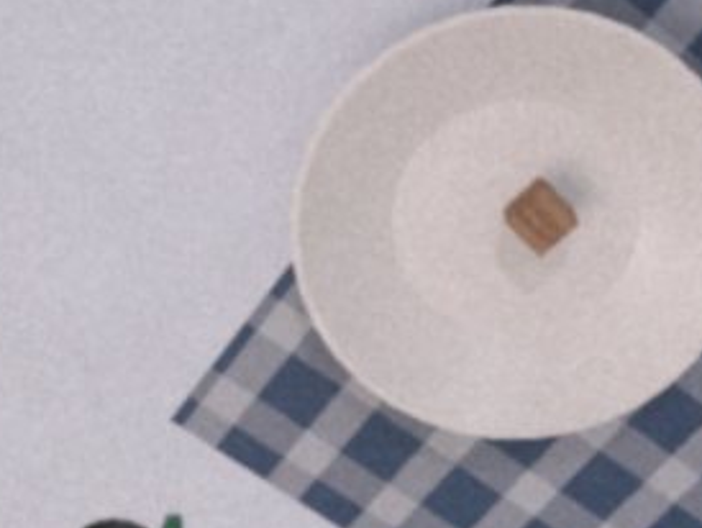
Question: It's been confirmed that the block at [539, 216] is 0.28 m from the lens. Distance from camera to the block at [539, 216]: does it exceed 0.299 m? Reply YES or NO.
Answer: NO

